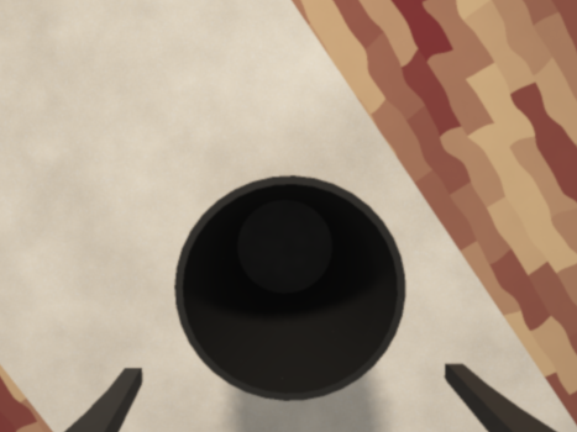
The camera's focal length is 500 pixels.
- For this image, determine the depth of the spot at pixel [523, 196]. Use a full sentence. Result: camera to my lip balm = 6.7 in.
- The camera is separated from the spot at pixel [523, 196] by 11.4 in.
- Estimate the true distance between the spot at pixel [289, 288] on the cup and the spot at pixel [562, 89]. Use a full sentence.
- The 3D distance between the spot at pixel [289, 288] on the cup and the spot at pixel [562, 89] comes to 7.3 in.
